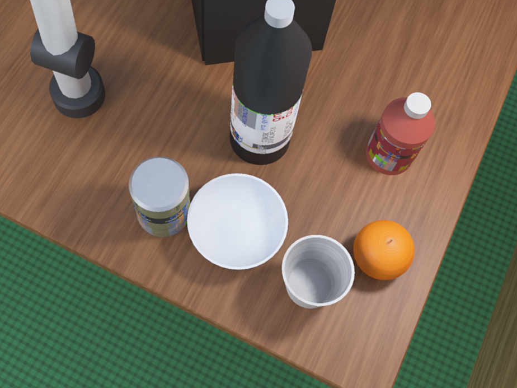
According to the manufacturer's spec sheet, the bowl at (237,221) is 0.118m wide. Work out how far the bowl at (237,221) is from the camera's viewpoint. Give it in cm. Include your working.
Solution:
Physical size = 11.8 cm (as stated)
Opposite edges: (187, 221), (287, 221)
Size in the image = 287 - 187 = 100 px
Focal length ≈ 680 px
Distance = focal length * physical size / size in the image = 680 * 11.8 / 100 = 80.2 cm
